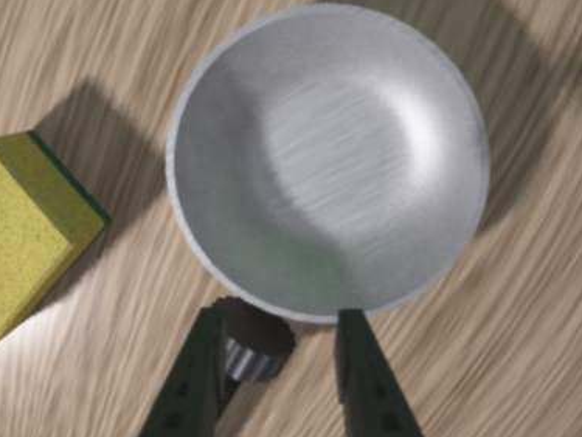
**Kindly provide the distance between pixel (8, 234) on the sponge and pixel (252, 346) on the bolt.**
11 cm

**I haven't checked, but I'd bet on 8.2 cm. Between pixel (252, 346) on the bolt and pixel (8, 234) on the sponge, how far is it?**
11 cm

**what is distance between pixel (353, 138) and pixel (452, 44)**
5.4 cm

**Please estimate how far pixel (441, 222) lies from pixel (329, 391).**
9.9 cm

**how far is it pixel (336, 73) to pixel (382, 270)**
7.6 cm

